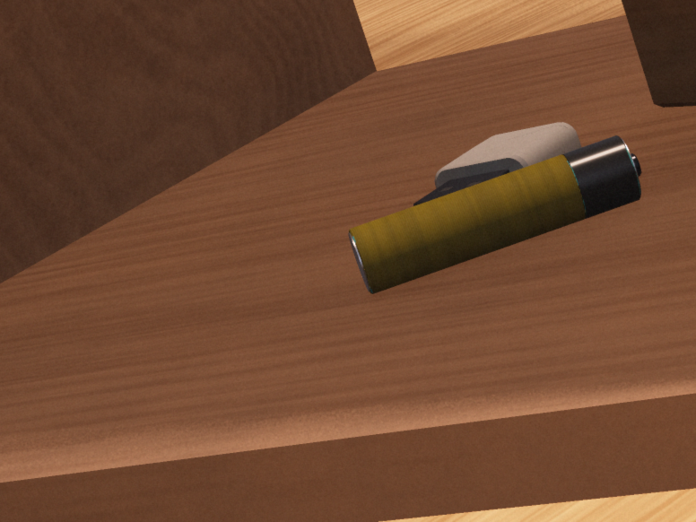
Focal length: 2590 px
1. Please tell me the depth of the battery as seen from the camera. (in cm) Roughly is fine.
39cm
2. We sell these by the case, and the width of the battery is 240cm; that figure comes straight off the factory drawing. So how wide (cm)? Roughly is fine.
240cm can't be right. It looks like about 1cm.
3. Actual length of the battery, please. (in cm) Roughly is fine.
5cm
